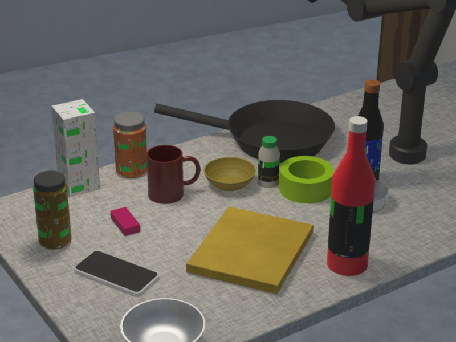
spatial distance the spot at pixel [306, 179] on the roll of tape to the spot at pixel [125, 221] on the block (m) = 0.4
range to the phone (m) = 1.9
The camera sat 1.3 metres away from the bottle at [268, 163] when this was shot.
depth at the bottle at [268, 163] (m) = 1.3
